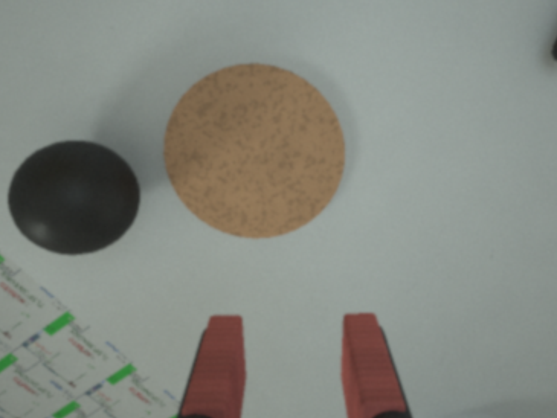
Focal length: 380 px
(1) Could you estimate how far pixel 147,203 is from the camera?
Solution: About 22.6 centimetres
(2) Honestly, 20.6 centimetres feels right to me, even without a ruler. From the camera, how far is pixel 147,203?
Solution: About 22.6 centimetres
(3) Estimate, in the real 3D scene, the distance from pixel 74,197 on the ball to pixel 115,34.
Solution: About 8.5 centimetres
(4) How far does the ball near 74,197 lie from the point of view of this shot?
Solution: About 16.8 centimetres
